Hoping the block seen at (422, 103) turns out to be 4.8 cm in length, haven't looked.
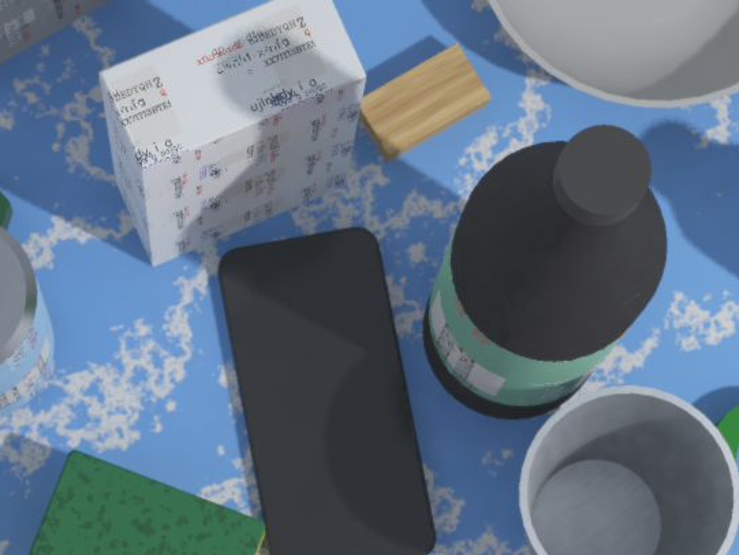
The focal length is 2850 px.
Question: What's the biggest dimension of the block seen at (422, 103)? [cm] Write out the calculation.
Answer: Distance from the camera ≈ 122.2 cm
Endpoints: (369, 133), (474, 72)
Apparent size = √((474 − 369)² + (133 − 72)²) = 121 px
Actual size = distance from the camera × apparent size ÷ focal length = 122.2 × 121 ÷ 2850 = 5.2 cm
